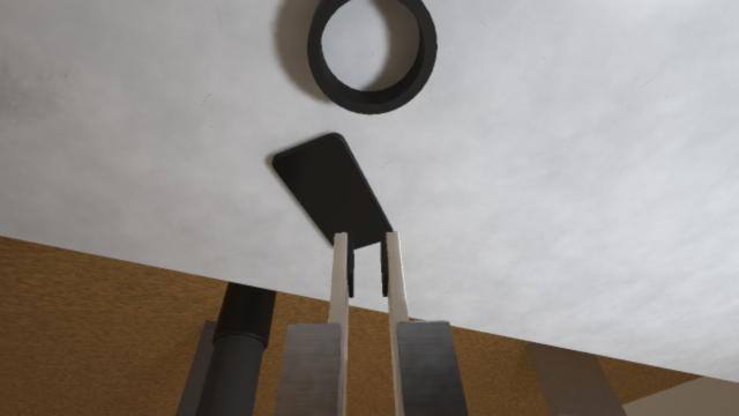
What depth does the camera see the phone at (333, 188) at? 351 mm
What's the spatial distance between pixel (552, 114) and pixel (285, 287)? 390 mm
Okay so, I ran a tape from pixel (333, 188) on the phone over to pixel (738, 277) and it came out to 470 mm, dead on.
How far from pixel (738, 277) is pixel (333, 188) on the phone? 470 mm
